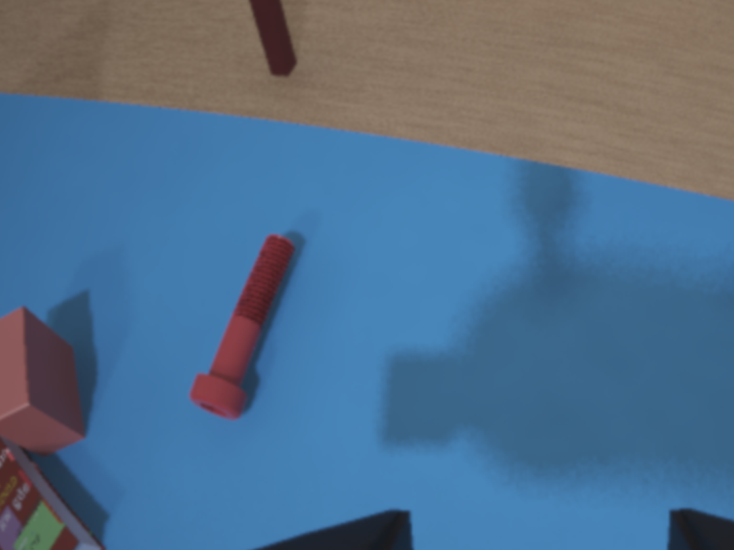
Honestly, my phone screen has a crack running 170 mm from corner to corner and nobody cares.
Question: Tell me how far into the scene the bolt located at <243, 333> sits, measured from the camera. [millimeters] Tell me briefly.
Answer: I'd estimate 264 mm.

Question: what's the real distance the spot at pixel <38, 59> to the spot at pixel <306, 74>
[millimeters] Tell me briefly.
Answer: About 1210 mm, straight-line.

